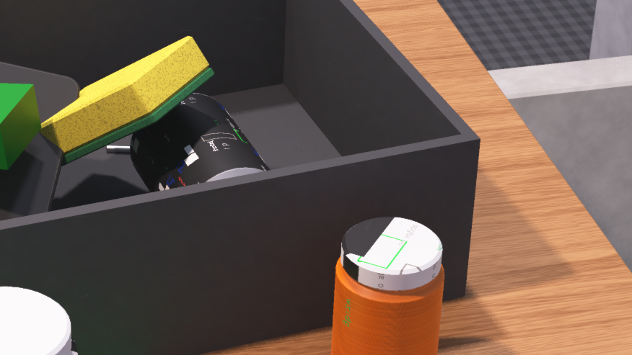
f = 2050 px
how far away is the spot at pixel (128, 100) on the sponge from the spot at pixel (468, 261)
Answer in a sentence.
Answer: The distance from the spot at pixel (128, 100) on the sponge to the spot at pixel (468, 261) is 10 in.
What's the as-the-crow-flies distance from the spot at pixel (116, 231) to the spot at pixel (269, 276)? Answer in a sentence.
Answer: The vector from the spot at pixel (116, 231) to the spot at pixel (269, 276) has a length of 4.4 in.
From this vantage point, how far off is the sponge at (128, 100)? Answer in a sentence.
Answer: The camera sees the sponge at (128, 100) at a depth of 51.2 in.
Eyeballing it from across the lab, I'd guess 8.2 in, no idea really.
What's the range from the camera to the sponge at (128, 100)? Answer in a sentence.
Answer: Relative to the camera, the sponge at (128, 100) sits at a depth of 51.2 in.
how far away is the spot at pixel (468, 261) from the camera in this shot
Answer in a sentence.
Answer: The scene depth at the spot at pixel (468, 261) is 53.9 in.
